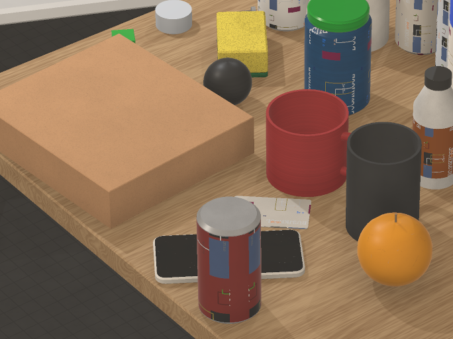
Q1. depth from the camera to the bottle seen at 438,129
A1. Somewhere near 289 cm.

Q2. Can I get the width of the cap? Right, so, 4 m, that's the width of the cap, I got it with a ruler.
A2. About 4 cm, going by the photo. Is 4 m a typo?

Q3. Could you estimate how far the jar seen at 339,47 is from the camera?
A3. Close to 299 cm.

